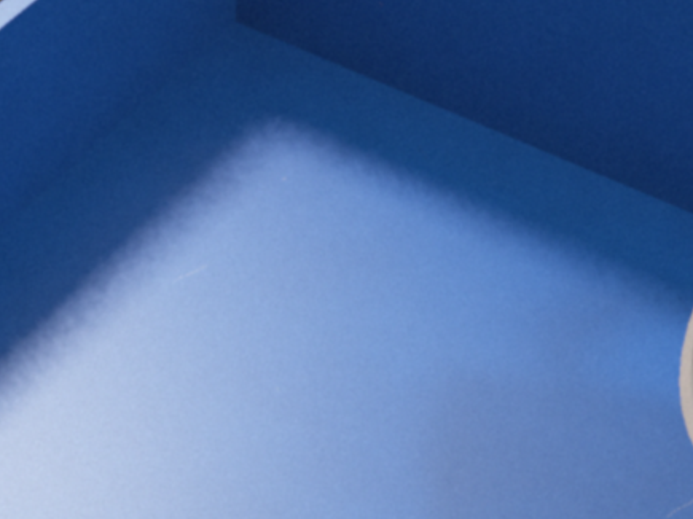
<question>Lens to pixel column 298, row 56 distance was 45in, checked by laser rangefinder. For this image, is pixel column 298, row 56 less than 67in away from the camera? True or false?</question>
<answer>true</answer>
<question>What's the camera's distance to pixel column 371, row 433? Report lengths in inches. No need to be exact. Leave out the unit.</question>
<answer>39</answer>
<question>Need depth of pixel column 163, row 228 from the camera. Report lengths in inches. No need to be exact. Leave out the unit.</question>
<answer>42</answer>
